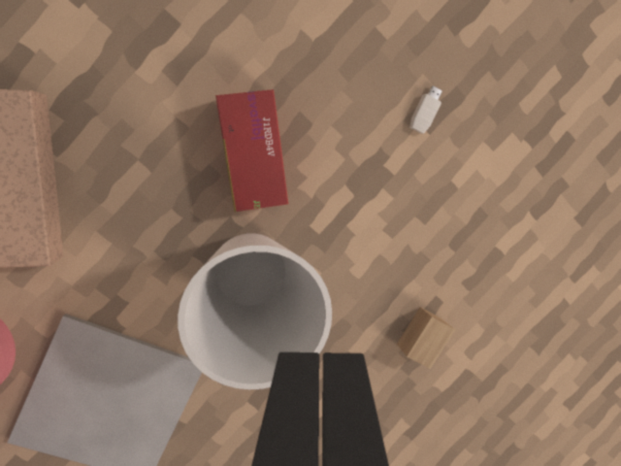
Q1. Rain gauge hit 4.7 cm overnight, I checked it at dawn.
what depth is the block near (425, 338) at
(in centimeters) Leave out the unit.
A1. 29.3

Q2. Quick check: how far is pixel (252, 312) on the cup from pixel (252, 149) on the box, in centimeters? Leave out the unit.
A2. 10.5

